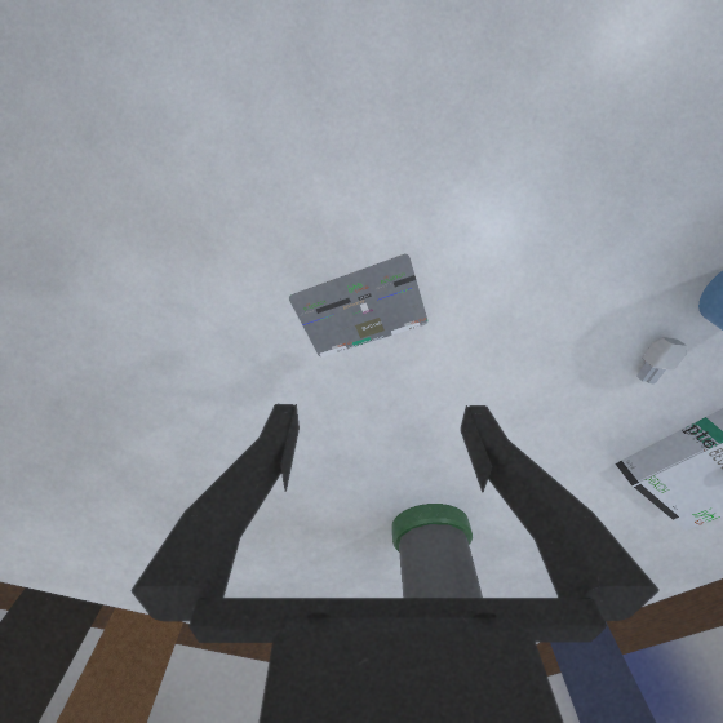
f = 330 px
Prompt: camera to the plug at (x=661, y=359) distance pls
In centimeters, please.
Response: 24.2 cm.

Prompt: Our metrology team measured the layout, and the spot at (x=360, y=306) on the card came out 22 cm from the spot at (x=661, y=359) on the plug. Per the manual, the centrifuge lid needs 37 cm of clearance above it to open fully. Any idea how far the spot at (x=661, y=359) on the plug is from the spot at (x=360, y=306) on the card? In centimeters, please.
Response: 22 cm.

